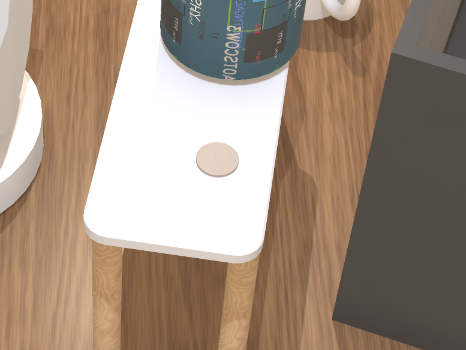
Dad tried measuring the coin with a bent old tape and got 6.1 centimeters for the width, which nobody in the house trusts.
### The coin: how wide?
2 centimeters

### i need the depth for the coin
66 centimeters

